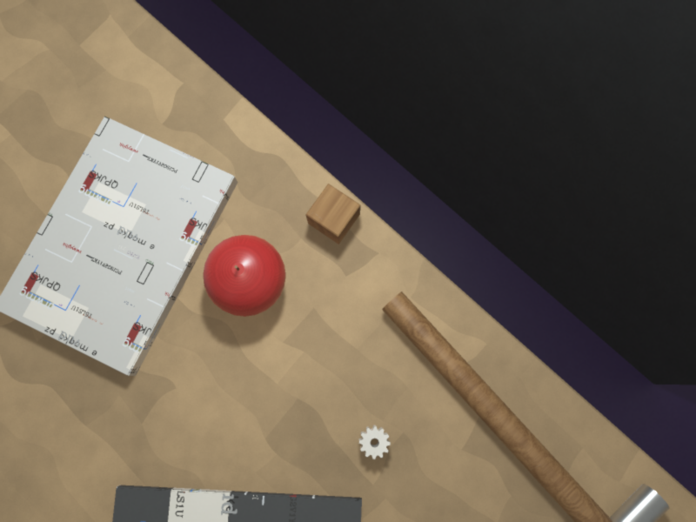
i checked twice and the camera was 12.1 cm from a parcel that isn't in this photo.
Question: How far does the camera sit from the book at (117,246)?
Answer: 57.9 cm

